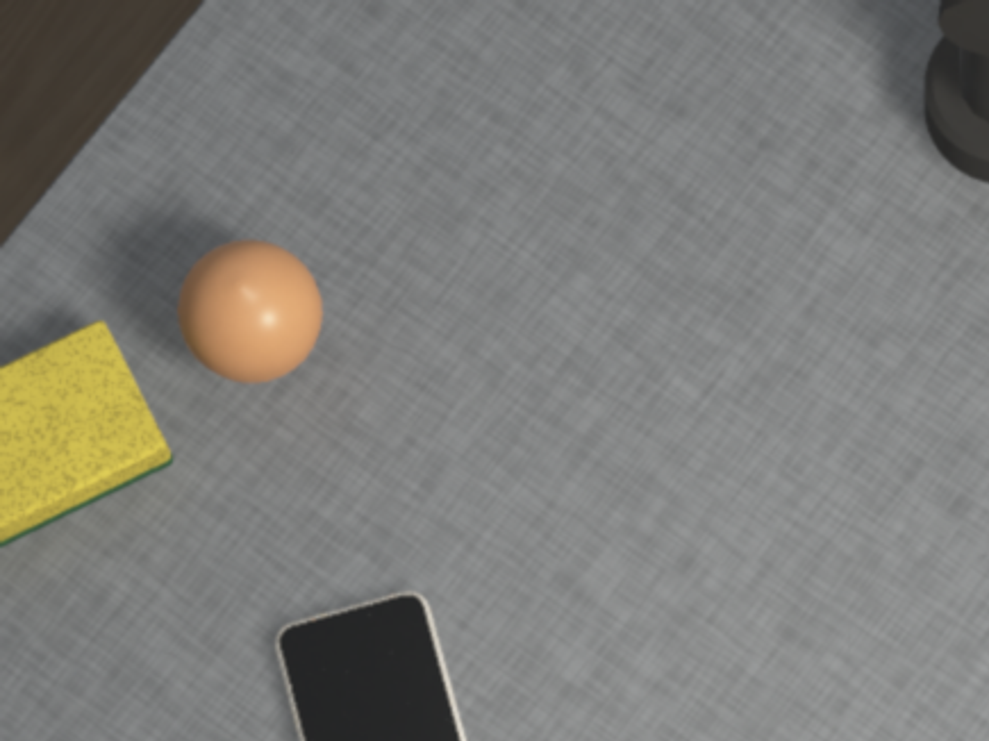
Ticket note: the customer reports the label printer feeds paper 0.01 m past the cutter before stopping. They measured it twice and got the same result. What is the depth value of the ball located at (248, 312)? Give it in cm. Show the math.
Real span ≈ 6.5 cm
Endpoints: (191, 350), (308, 272)
Span in pixels = sqrt((308 - 191)^2 + (350 - 272)^2) = 141 px
Focal length ≈ 4190 px
Distance from the camera = focal length * real span / span in pixels = 4190 * 6.5 / 141 = 193.2 cm
